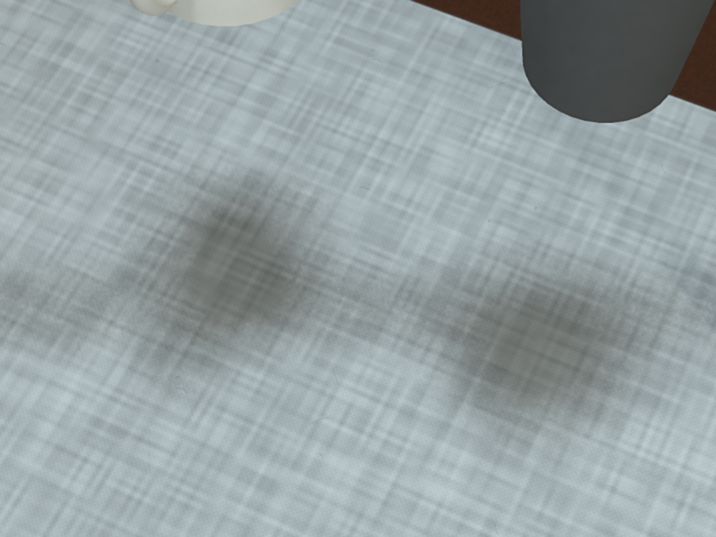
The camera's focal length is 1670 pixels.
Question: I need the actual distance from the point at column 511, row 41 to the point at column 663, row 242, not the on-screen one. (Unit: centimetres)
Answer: 15.8

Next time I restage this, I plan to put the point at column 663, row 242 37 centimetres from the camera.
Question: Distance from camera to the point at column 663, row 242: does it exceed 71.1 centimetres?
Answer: yes

